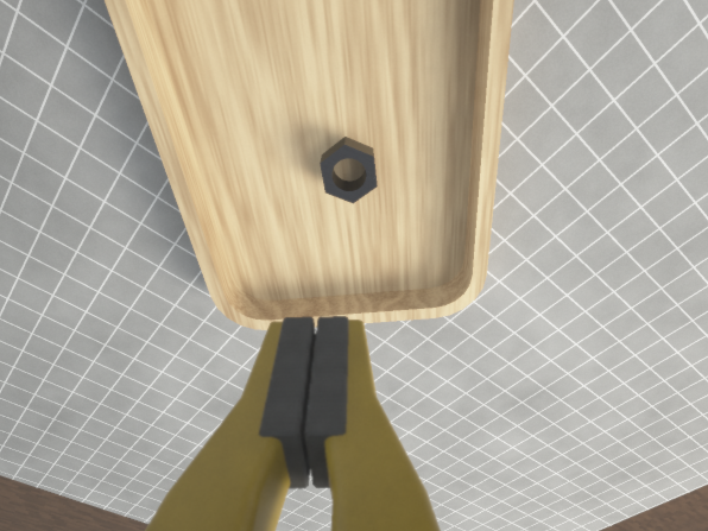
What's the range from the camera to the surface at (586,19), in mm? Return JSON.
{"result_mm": 175}

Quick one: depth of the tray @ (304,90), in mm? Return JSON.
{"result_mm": 188}

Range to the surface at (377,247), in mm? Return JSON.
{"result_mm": 233}

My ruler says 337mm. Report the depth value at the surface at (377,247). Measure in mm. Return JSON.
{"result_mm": 337}

